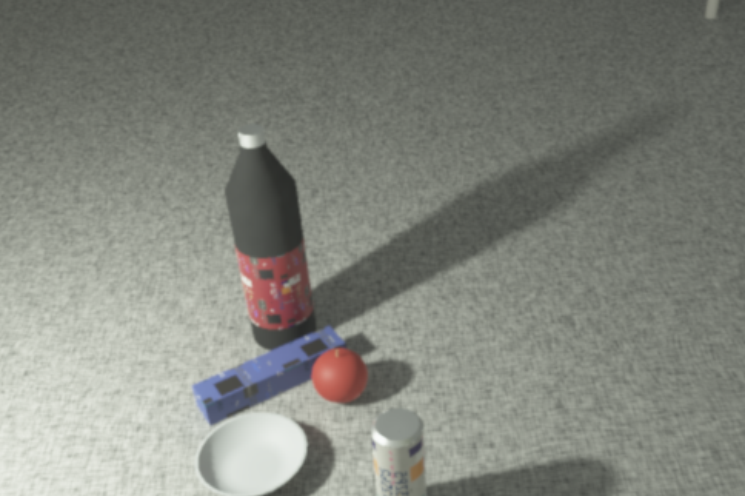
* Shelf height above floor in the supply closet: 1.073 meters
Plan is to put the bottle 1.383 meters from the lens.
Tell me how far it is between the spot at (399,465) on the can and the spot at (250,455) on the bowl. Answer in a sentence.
The segment joining the spot at (399,465) on the can and the spot at (250,455) on the bowl has a length of 0.234 meters.
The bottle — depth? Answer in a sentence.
The depth of the bottle is 1.036 meters.
